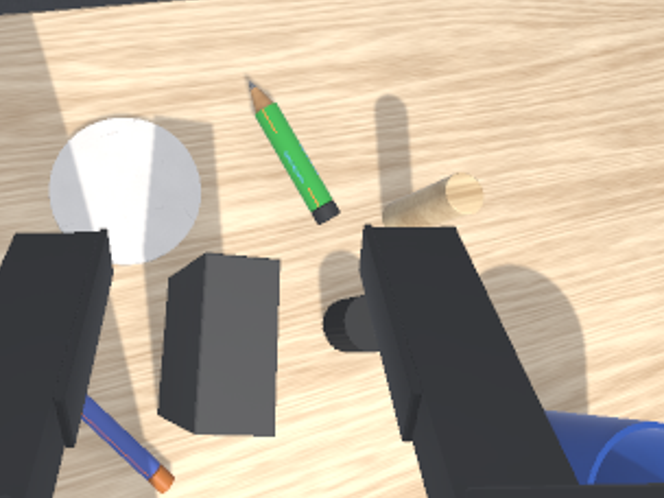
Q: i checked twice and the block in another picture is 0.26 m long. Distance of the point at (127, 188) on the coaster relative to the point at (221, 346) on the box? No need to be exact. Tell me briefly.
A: About 0.13 m apart.
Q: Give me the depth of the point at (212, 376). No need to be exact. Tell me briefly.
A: About 0.27 m.
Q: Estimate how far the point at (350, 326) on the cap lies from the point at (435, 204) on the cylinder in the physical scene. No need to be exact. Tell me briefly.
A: About 0.08 m apart.
